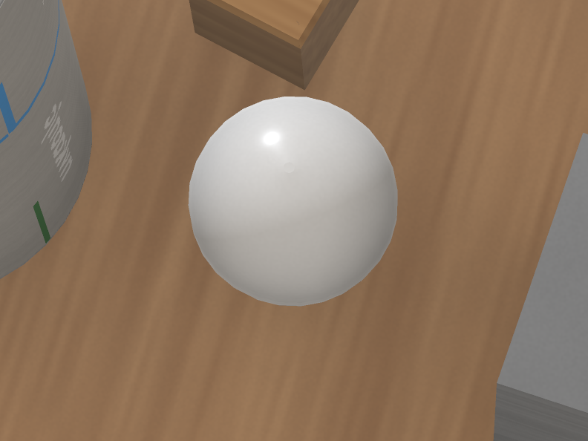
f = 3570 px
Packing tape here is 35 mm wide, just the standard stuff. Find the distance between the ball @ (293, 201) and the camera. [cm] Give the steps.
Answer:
Real size ≈ 3.9 cm
Opposite edges: (188, 201), (397, 201)
Size in pixels = 397 - 188 = 209 px
Depth = focal length × real size / size in pixels = 3570 × 3.9 / 209 = 66.6 cm
